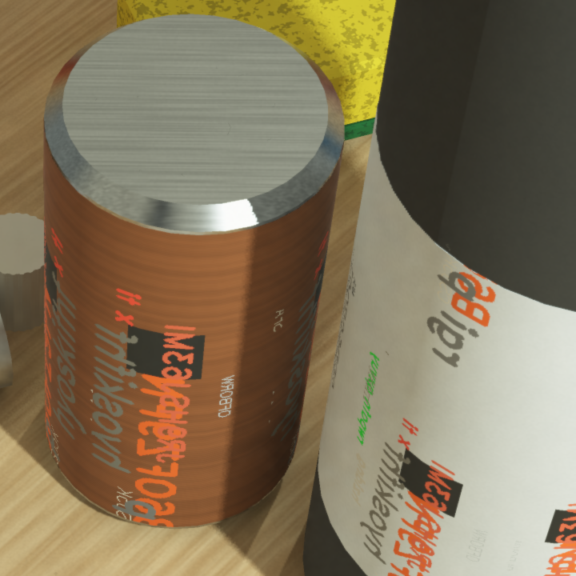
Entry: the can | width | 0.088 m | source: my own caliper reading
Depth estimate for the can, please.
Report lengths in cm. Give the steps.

Actual size = 8.8 cm (given)
Edge pixels: (44, 271), (323, 271)
Size in pixels = 323 - 44 = 279 px
Focal length: about 2090 px
Distance = focal length * actual size / size in pixels = 2090 * 8.8 / 279 = 65.9 cm
